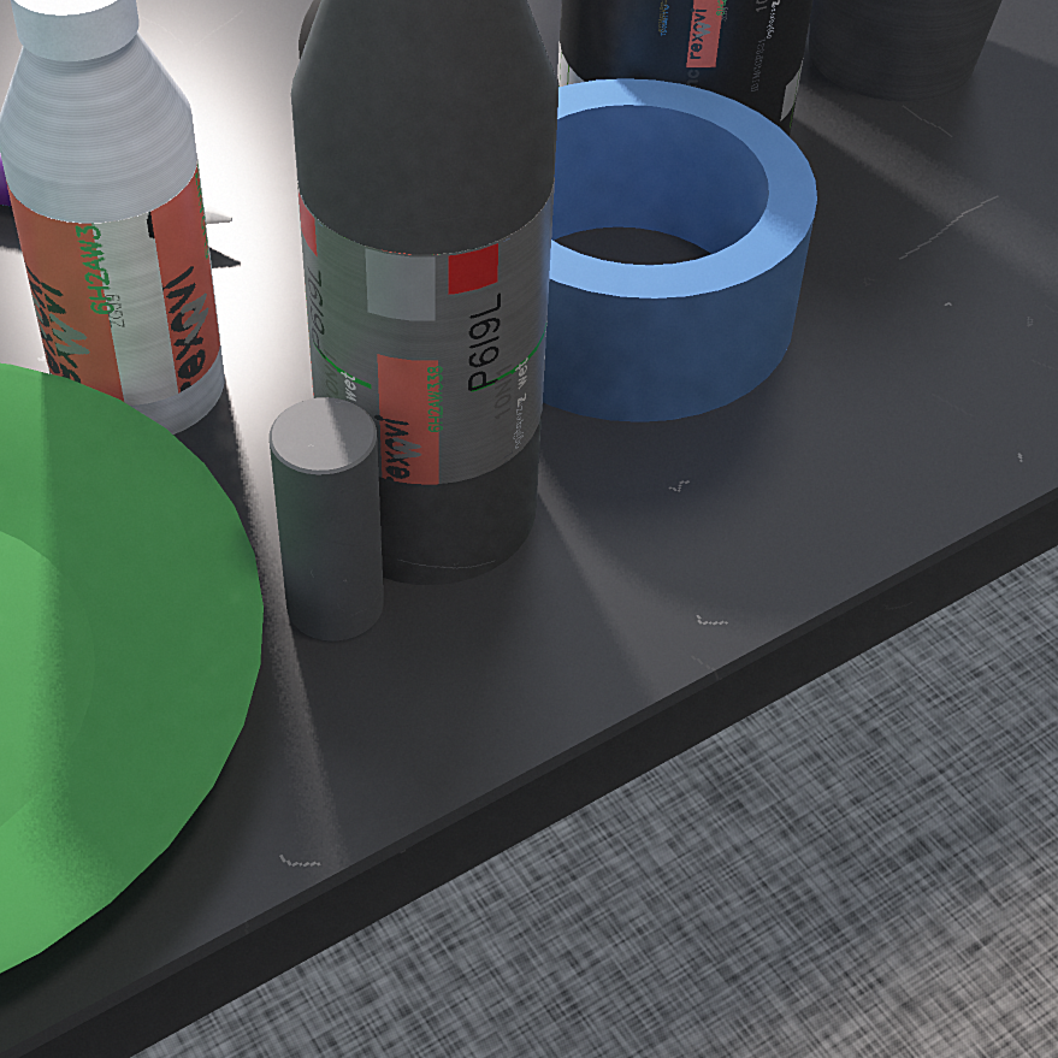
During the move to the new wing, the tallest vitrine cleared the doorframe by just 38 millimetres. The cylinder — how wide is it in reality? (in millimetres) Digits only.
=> 25
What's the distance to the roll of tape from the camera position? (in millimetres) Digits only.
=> 565
